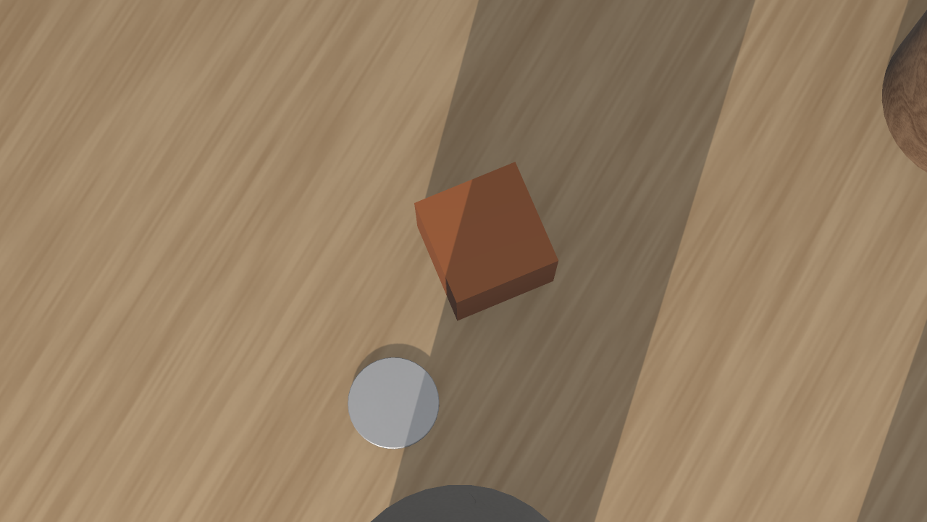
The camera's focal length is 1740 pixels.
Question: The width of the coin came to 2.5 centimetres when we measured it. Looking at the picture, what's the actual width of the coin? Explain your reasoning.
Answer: Actual span = 2.5 cm (as stated)
There's nothing to calculate: the width is 2.5 cm.
